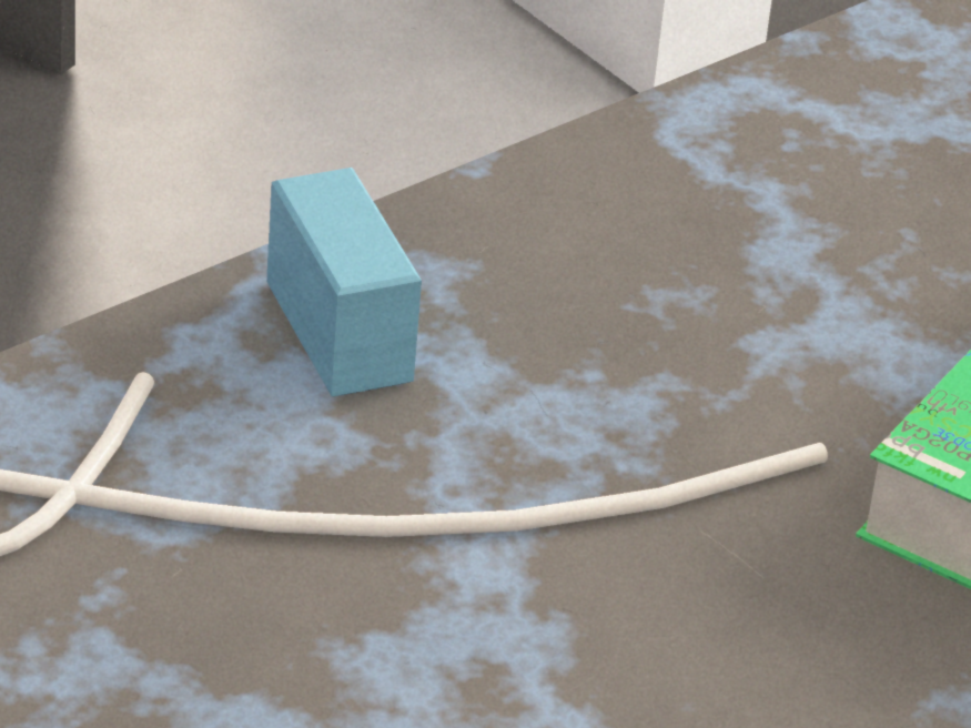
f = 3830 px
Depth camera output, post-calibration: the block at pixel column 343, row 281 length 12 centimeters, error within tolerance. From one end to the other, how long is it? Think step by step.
Real size = 12.0 cm (given)
So the length is 12.0 cm.
